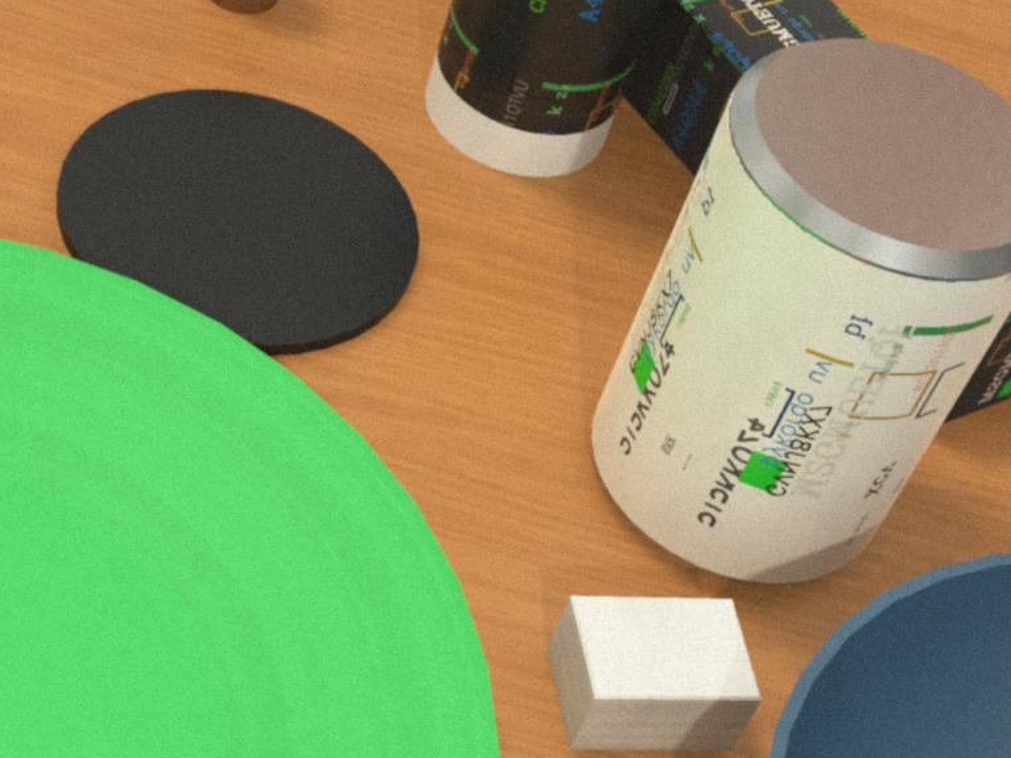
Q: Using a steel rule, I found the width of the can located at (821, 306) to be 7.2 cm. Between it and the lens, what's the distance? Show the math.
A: Actual size ~ 7.2 cm, as given
Endpoints: (675, 225), (956, 397)
Size in pixels = sqrt((956 - 675)**2 + (397 - 225)**2) = 329 px
Focal length ~ 2260 px
Depth = focal length * actual size / size in pixels = 2260 * 7.2 / 329 = 49.5 cm
